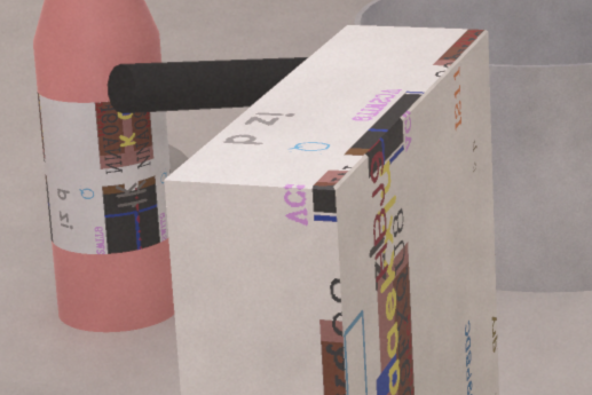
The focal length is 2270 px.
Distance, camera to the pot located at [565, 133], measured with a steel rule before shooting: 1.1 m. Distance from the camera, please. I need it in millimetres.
I'll go with the given 1100mm.

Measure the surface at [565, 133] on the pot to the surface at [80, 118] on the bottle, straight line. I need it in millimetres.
It comes to 234mm.

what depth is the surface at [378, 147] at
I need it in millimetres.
712mm.

